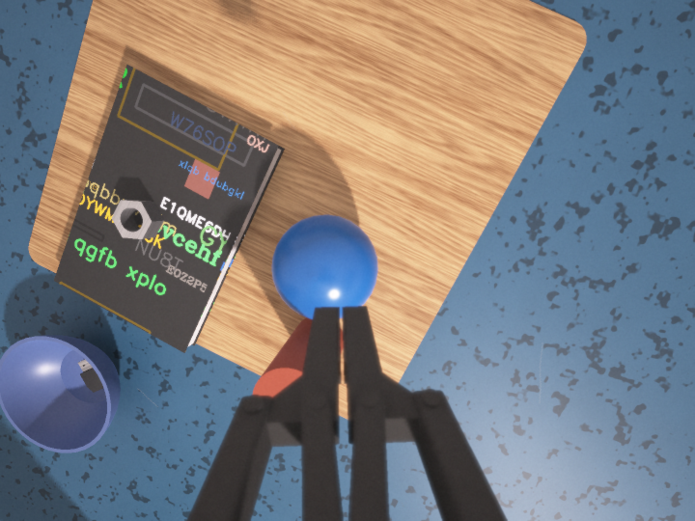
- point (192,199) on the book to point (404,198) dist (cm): 14.8
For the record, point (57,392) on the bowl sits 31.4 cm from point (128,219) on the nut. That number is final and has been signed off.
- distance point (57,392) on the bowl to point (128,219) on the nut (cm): 31.4
